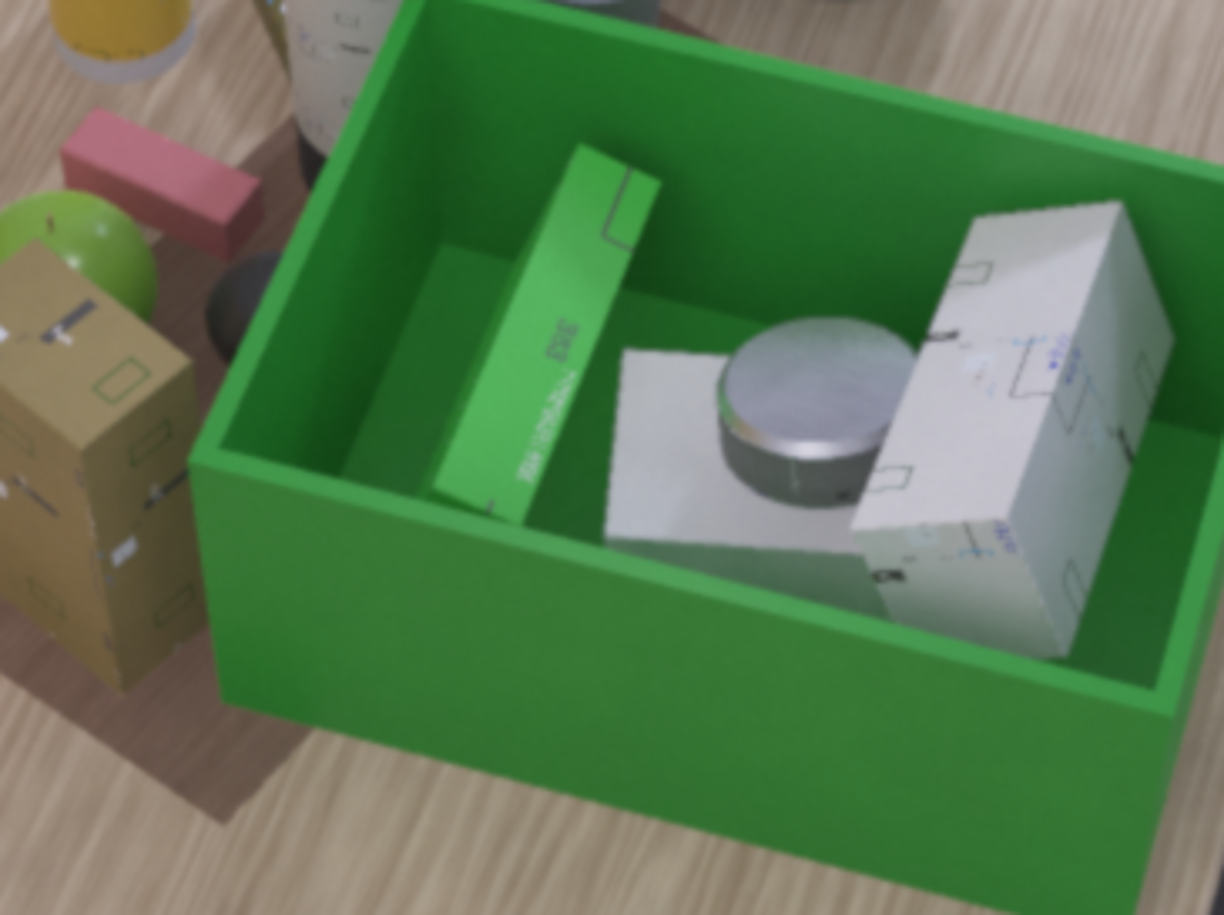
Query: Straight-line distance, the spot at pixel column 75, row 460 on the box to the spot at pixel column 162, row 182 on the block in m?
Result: roughly 0.28 m
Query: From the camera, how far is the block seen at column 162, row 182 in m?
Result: roughly 1.82 m
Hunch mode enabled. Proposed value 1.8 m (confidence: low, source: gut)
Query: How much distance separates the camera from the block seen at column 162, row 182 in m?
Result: roughly 1.82 m
